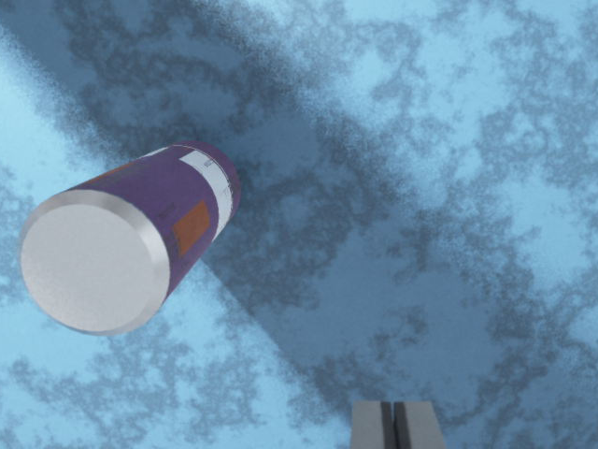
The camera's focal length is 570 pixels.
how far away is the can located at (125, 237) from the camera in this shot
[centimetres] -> 18.9
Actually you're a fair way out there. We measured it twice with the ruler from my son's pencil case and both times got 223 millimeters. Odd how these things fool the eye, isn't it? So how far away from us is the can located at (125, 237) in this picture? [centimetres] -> 22.3
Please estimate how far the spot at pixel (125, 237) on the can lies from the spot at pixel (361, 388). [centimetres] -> 24.7
